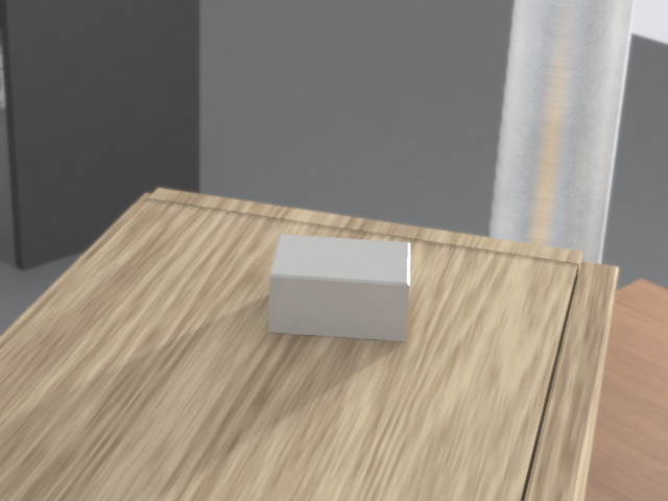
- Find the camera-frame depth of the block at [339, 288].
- About 44.6 cm
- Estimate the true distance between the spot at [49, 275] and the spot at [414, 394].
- About 325.4 cm
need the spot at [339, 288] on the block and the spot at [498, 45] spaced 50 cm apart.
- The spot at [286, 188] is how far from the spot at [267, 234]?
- About 365 cm
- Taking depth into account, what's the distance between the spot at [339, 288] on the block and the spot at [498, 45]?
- About 525.2 cm
